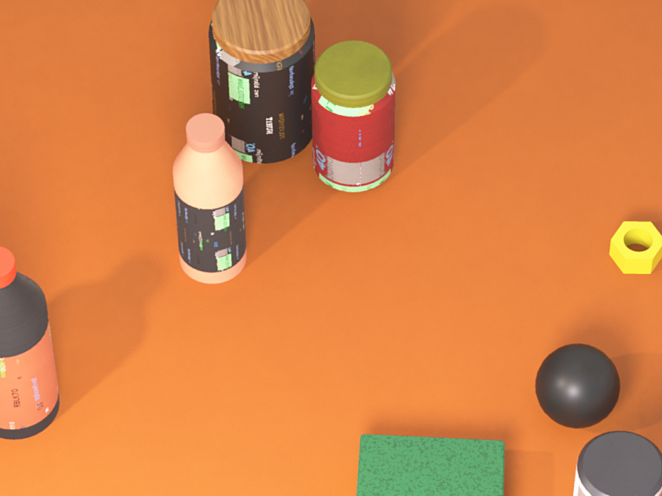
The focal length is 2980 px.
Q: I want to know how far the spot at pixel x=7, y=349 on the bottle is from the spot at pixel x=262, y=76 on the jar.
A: Approximately 0.33 m
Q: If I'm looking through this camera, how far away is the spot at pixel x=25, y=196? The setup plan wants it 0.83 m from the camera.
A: Approximately 2.49 m
